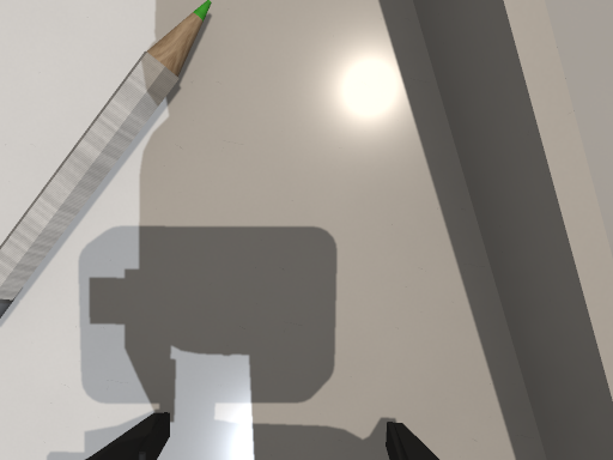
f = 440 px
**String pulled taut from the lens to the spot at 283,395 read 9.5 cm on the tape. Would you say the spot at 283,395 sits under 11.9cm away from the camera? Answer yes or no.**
Yes

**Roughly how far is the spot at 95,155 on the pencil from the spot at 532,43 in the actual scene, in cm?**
7.4

